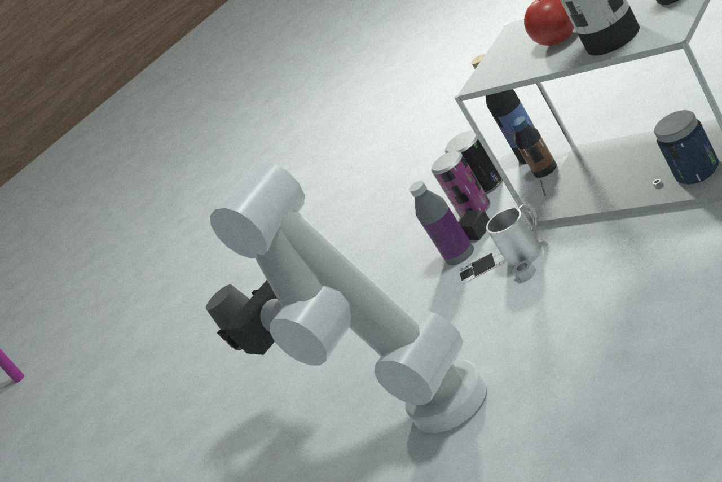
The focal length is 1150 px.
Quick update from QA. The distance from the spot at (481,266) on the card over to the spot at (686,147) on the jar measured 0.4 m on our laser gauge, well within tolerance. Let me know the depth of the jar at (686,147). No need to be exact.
1.8 m.

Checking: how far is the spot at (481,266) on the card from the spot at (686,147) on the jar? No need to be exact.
0.4 m.

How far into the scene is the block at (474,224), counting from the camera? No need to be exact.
2 m.

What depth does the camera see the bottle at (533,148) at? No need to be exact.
2.1 m.

